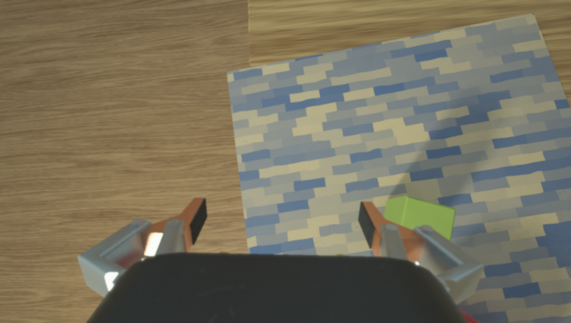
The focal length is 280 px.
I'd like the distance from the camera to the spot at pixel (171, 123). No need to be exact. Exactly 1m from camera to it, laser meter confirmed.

1m, going by the figure you gave.

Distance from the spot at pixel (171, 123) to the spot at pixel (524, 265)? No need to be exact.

It comes to 1.01m.

